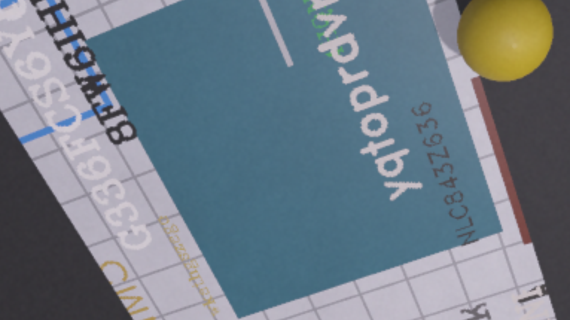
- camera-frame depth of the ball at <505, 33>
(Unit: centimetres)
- around 29.6 centimeters
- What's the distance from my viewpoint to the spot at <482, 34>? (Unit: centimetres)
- around 30.1 centimeters
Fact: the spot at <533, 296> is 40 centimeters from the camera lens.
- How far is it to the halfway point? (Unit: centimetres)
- 20 centimeters
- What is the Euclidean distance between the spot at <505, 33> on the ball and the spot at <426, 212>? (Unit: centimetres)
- around 12 centimeters
